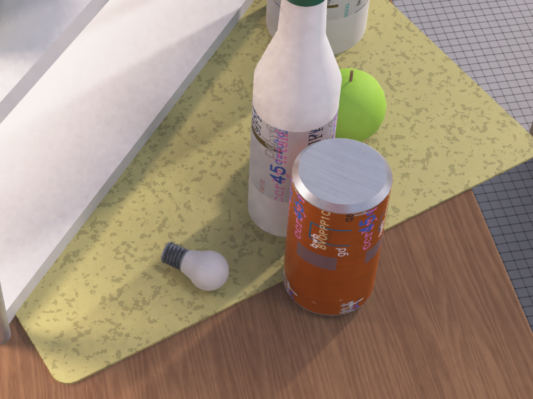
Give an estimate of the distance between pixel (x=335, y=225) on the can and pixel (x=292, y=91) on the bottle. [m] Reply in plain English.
The segment joining pixel (x=335, y=225) on the can and pixel (x=292, y=91) on the bottle has a length of 0.094 m.
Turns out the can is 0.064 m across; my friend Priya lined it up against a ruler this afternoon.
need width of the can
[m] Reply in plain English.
In reality, the can is 0.064 m wide.
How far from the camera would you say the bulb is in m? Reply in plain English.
The bulb is at a depth of 0.877 m.
